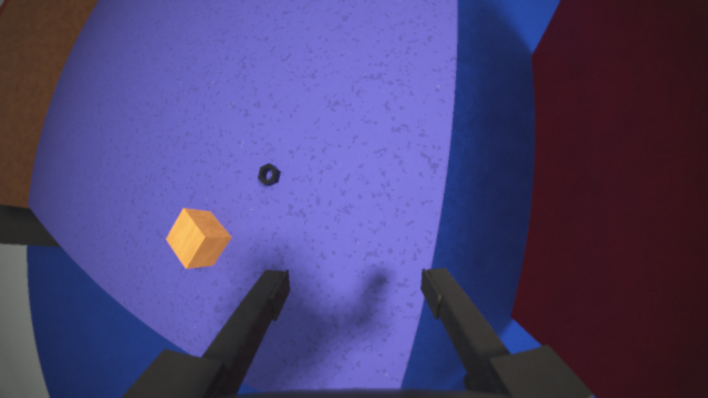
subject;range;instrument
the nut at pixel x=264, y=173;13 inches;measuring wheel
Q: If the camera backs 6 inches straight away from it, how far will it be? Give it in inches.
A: 19 inches
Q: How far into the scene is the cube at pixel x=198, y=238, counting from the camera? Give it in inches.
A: Roughly 11.3 inches
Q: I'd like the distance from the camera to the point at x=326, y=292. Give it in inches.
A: Roughly 11.8 inches
